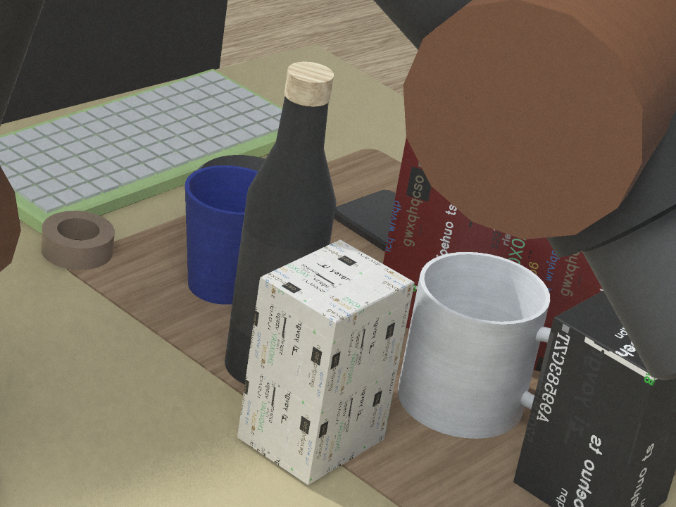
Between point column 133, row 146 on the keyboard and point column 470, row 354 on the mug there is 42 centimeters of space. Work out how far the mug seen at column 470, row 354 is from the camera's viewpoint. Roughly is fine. 121 centimeters.
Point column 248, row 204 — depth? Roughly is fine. 120 centimeters.
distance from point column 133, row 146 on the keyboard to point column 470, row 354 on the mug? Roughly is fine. 42 centimeters.
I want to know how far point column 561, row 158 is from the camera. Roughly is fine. 76 centimeters.
